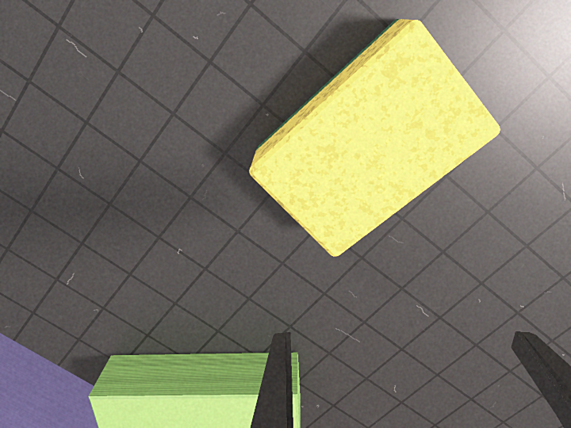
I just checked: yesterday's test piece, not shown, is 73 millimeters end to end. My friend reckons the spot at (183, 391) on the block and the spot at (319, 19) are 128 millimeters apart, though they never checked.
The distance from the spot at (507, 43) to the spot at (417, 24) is 61 millimeters.
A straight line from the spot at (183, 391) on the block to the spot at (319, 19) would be 207 millimeters long.
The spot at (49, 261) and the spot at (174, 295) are 73 millimeters apart.
